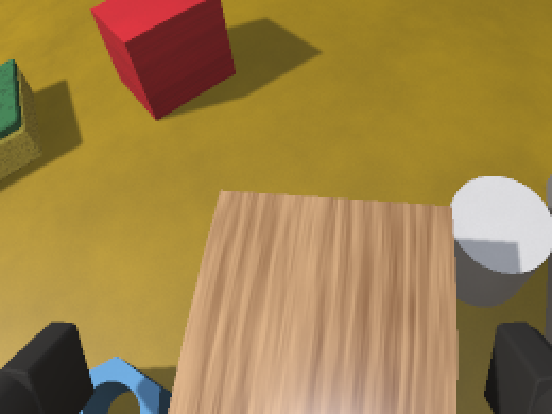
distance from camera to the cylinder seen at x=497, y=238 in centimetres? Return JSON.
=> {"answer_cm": 12.6}
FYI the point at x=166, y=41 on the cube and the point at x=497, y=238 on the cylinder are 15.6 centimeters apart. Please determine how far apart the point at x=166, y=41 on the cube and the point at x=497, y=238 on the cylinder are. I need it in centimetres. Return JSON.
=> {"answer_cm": 15.6}
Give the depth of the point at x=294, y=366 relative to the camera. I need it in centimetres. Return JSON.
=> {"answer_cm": 8.6}
